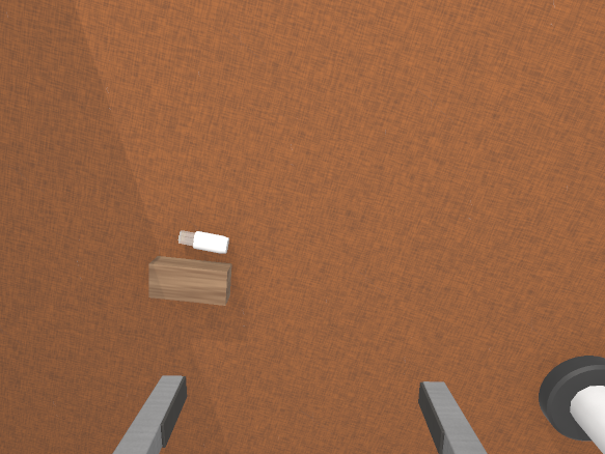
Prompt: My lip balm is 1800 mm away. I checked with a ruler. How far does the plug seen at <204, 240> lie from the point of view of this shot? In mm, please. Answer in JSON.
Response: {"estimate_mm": 415}

